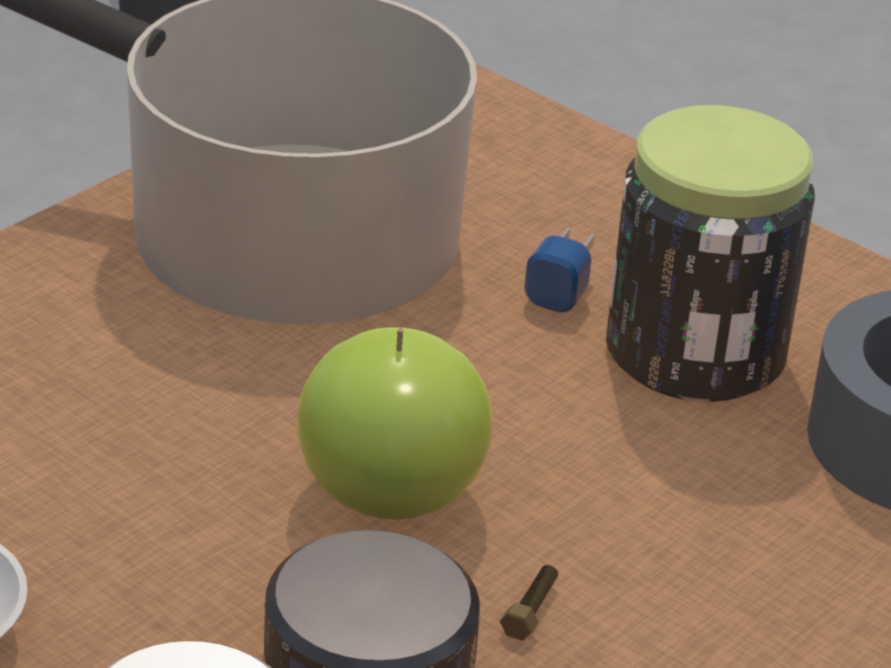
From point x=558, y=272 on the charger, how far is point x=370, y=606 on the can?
274 mm
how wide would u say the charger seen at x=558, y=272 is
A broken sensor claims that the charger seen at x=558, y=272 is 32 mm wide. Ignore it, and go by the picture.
31 mm
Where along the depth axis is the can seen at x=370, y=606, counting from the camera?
957 mm
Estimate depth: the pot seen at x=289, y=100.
1290 mm
